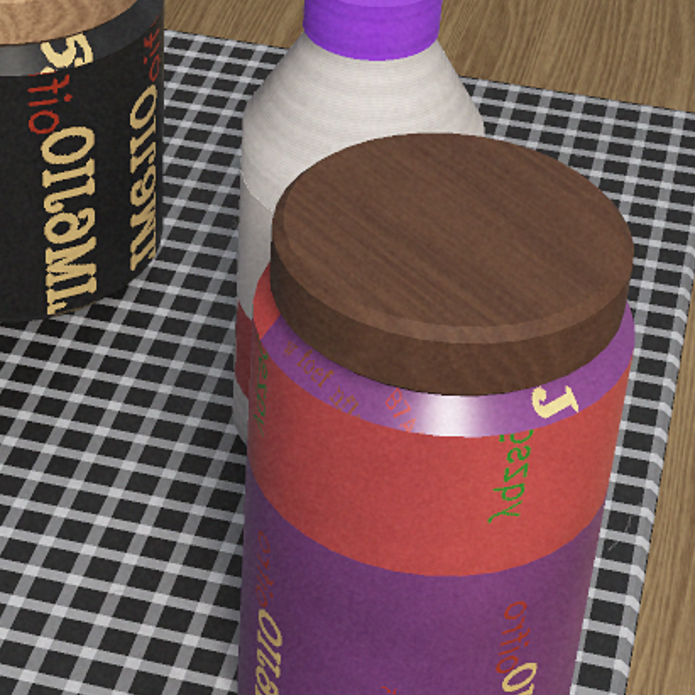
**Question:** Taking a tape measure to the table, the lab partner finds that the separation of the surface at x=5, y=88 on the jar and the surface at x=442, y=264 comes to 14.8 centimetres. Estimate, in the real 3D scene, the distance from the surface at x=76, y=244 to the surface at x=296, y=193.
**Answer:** 14.2 centimetres

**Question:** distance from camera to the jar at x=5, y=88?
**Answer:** 41.8 centimetres

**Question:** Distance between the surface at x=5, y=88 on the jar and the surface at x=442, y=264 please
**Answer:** 14.8 centimetres

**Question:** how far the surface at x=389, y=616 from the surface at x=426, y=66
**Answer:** 11.1 centimetres

